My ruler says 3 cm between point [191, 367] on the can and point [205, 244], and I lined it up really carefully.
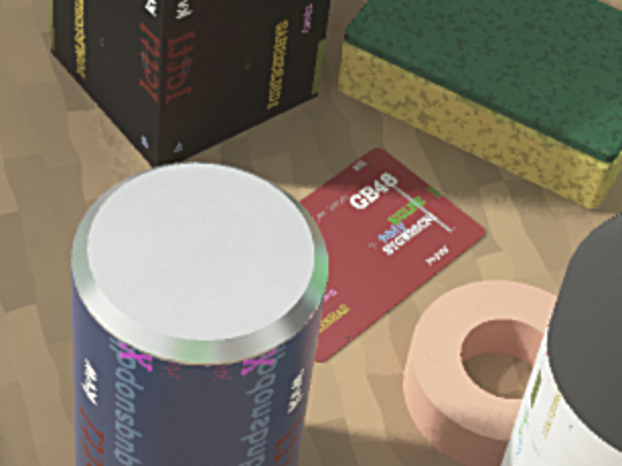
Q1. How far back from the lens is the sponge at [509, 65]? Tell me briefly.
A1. The depth is 55.1 cm.

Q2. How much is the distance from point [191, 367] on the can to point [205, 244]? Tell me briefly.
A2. I'll go with the given 3 cm.

